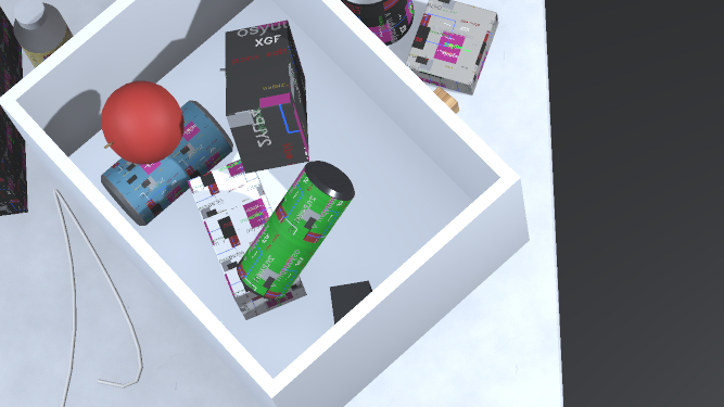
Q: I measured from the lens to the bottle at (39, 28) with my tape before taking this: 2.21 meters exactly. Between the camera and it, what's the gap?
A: 2.21 meters.
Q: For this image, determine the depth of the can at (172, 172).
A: 2.18 meters.
